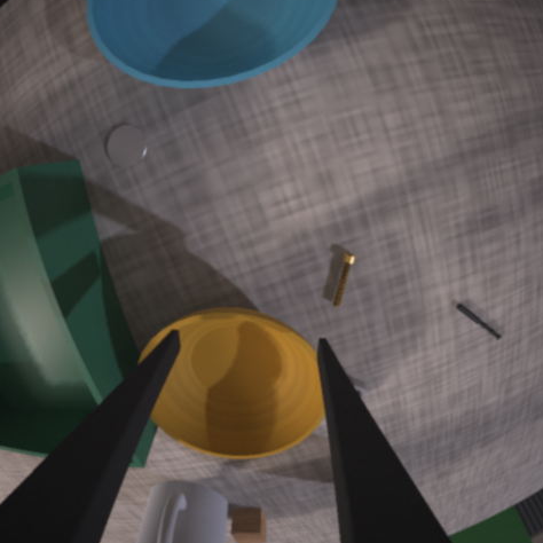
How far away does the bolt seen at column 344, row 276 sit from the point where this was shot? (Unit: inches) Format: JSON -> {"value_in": 6.6}
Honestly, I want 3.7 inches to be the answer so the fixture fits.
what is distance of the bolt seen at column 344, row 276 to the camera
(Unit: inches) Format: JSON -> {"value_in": 6.6}
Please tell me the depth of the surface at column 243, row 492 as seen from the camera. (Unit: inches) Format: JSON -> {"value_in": 9.5}
